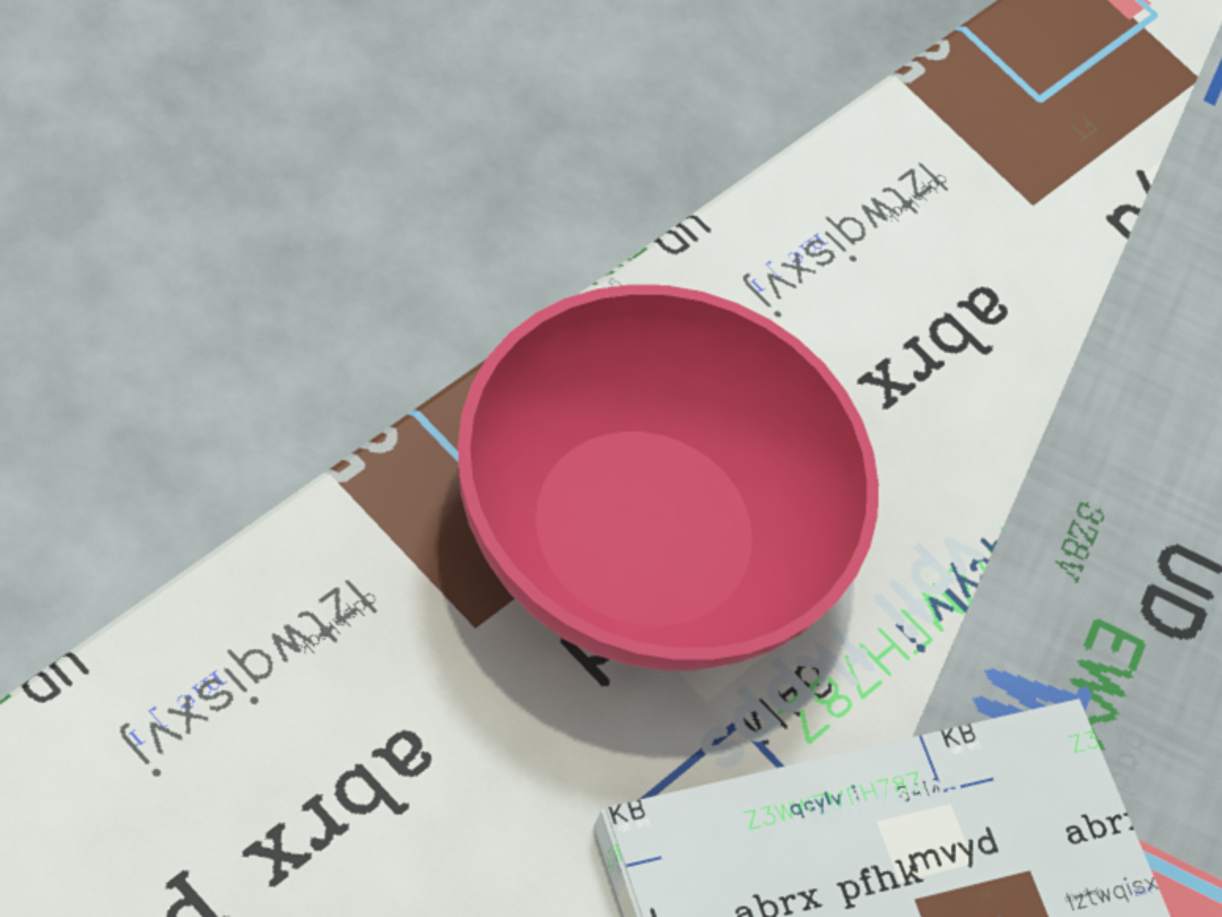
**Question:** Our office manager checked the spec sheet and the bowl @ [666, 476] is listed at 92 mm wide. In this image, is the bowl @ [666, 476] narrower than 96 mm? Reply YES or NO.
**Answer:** YES.

